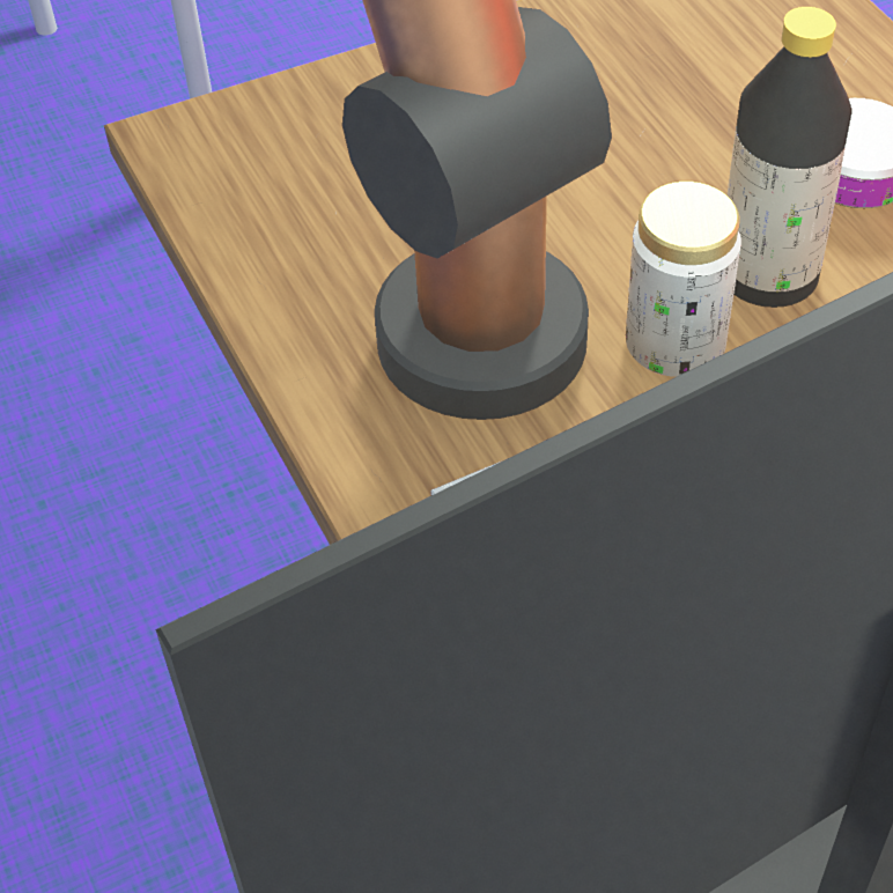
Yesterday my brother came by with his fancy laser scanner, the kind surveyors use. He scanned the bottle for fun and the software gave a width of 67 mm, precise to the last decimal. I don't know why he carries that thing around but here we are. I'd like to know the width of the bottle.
67 mm, going by the figure you gave.
